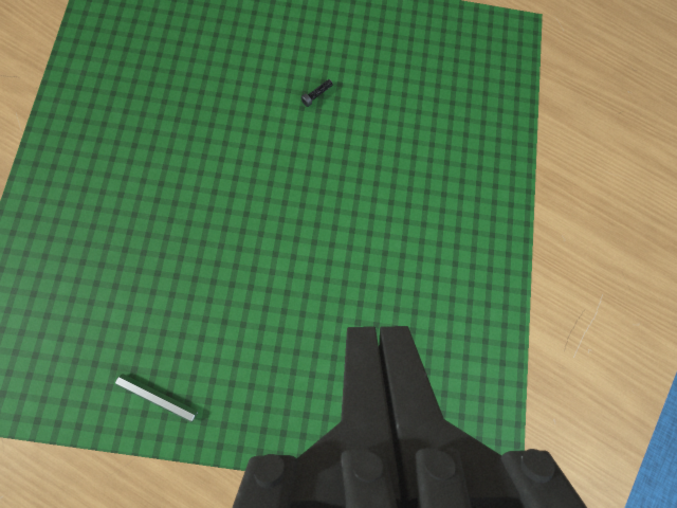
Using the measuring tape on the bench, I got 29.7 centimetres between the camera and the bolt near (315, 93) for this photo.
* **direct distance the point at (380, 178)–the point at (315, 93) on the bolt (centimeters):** 8.2
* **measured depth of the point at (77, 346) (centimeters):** 25.8
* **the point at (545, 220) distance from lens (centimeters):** 29.4
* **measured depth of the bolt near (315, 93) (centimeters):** 29.7
